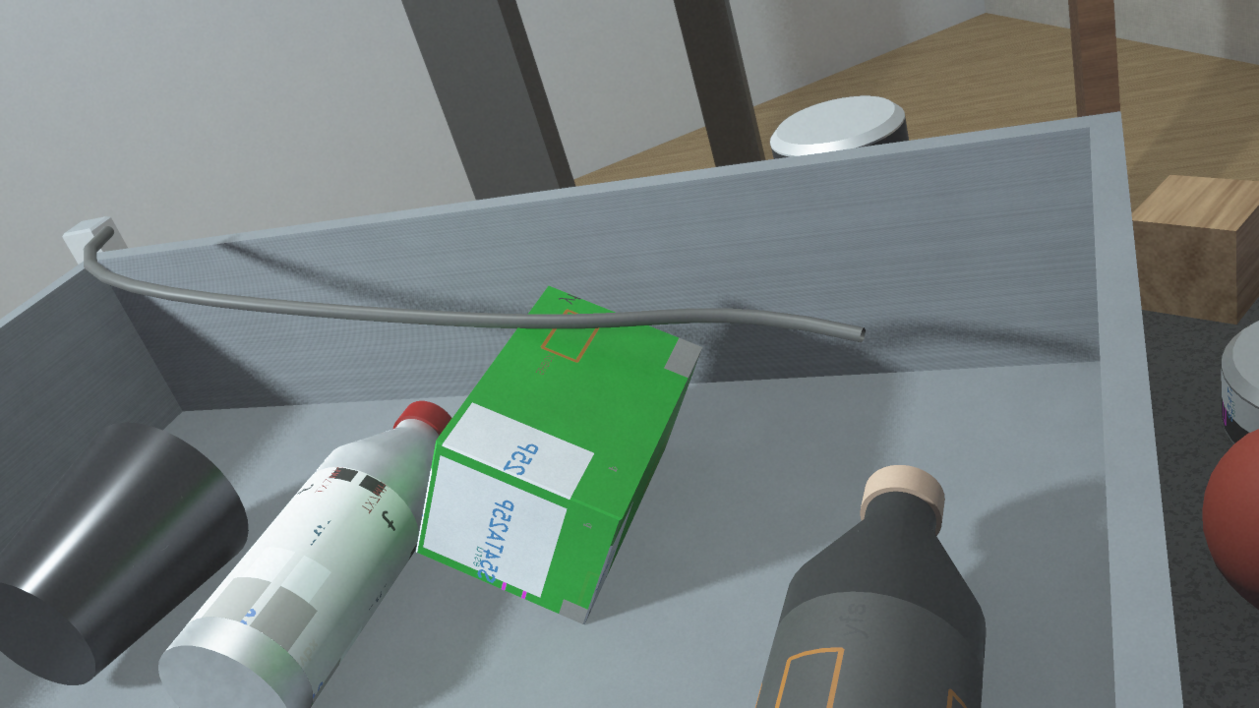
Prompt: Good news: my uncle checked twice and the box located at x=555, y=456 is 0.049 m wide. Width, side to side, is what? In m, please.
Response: 0.049 m wide.

